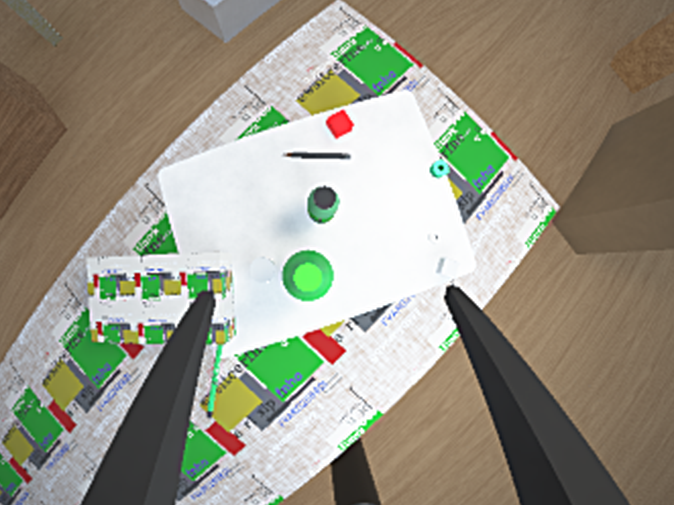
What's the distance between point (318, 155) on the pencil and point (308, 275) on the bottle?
266 mm
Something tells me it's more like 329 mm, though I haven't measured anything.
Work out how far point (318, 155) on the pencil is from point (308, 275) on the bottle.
266 mm
